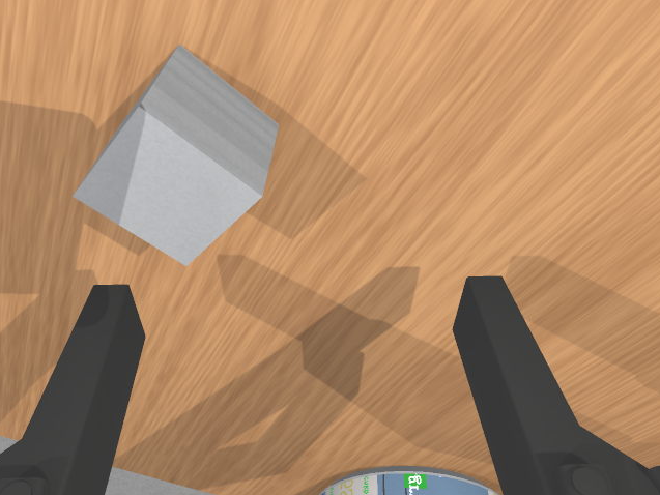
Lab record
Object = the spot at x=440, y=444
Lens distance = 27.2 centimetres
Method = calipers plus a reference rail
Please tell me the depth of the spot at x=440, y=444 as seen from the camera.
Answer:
27.2 centimetres
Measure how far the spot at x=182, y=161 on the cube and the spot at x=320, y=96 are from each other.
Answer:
4.5 centimetres
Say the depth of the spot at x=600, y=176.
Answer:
15.8 centimetres
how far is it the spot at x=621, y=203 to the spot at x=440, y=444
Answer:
16 centimetres
